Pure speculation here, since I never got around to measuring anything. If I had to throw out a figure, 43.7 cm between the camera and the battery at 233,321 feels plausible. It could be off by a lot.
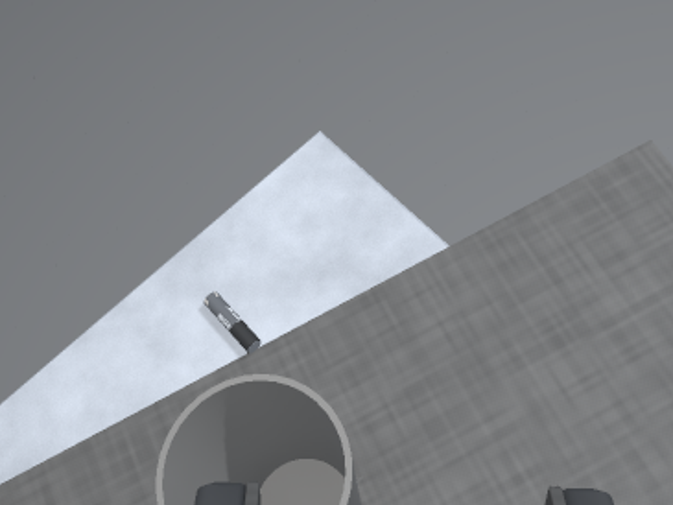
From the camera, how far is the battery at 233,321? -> Around 52.3 cm.
